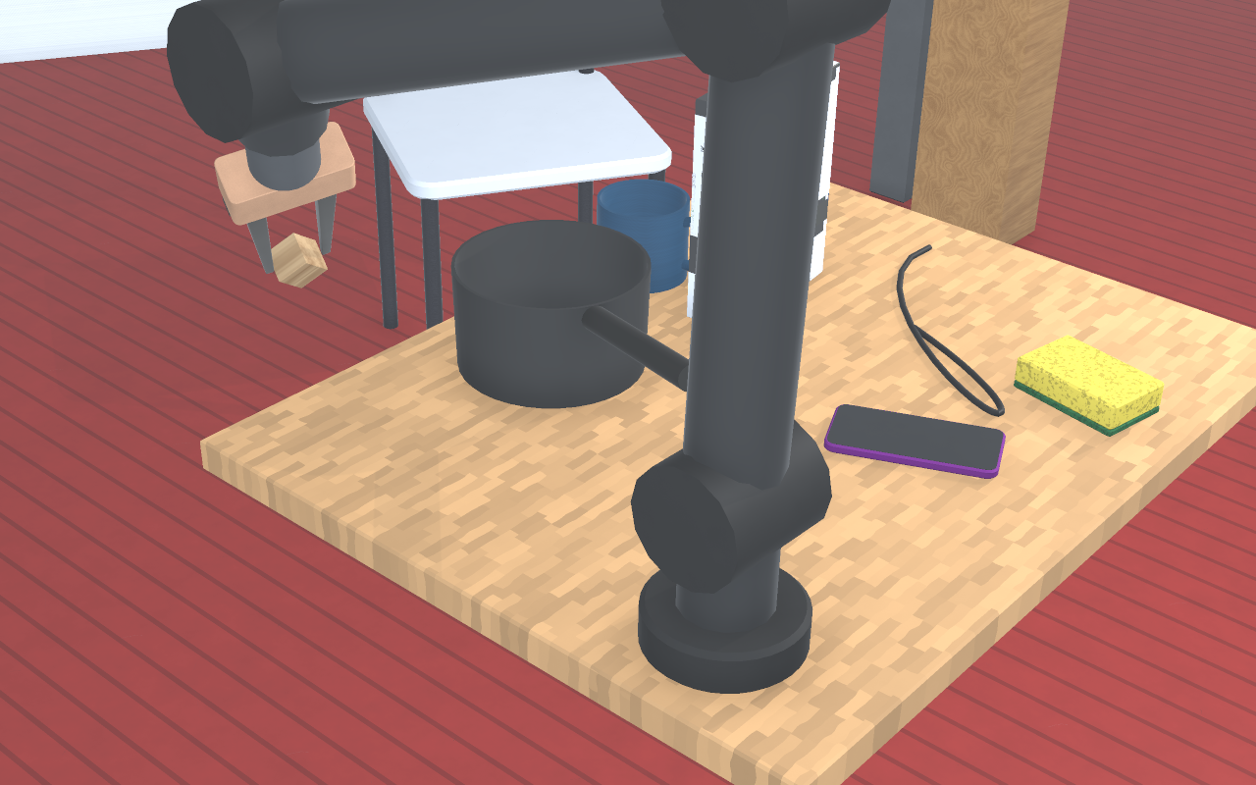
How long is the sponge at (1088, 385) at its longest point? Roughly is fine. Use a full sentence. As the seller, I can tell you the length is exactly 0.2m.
The longest visible dimension of the sponge at (1088, 385) is 0.2m.
